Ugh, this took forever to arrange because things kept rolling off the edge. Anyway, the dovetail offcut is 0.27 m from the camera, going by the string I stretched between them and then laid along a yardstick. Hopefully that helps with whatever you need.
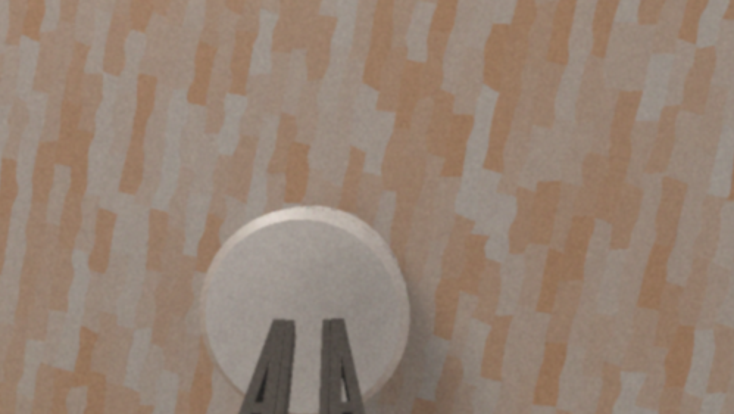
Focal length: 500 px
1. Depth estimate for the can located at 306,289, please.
0.193 m.
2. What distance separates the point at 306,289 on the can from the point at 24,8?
0.191 m.
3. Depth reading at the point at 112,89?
0.228 m.
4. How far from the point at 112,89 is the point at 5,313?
0.121 m.
